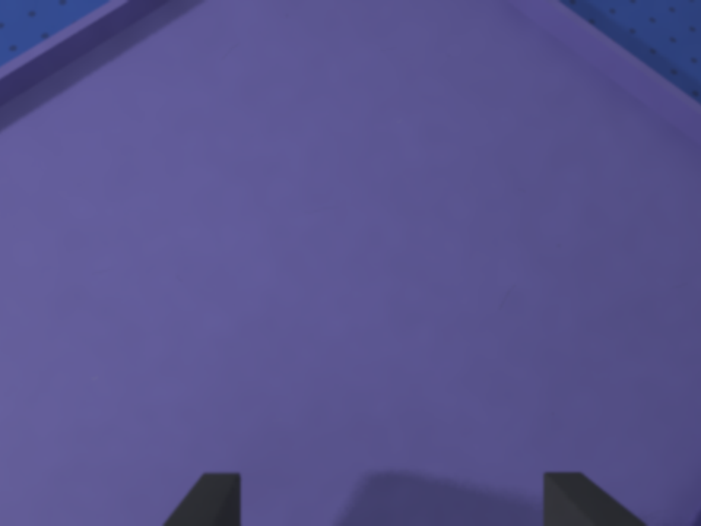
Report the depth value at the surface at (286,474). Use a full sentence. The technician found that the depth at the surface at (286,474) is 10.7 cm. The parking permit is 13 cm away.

In camera coordinates, the surface at (286,474) has a depth of 10.7 cm.

